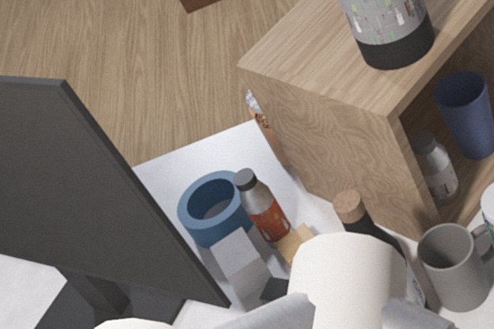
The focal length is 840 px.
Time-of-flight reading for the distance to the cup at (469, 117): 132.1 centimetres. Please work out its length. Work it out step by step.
Depth ≈ 132.1 cm (your figure)
Edges: (451, 74), (491, 153)
Span in the image = √((491 − 451)² + (153 − 74)²) = 89 px
Real span = depth × span in the image ÷ focal length = 132.1 × 89 ÷ 840 = 14.0 cm
